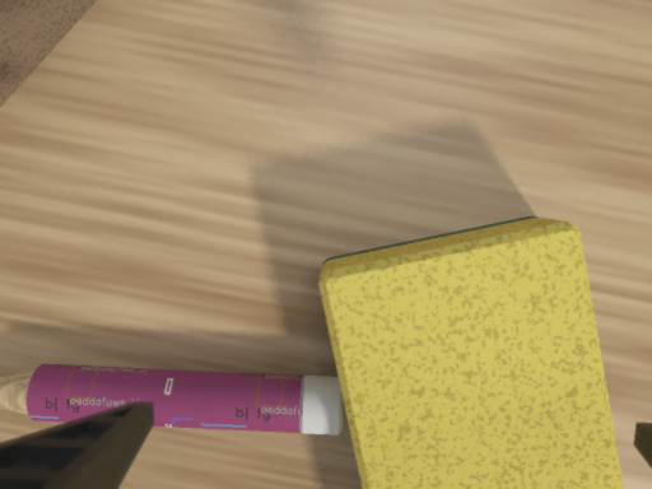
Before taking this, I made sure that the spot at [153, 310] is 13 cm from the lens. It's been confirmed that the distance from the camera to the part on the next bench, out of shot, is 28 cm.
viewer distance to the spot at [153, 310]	13 cm
